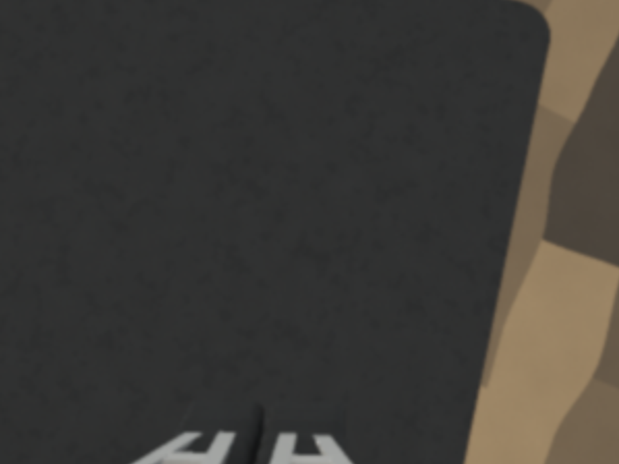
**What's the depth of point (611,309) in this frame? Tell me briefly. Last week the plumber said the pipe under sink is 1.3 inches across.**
Depth: 10 inches.

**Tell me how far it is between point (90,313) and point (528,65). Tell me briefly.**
Straight line: 5.4 inches.

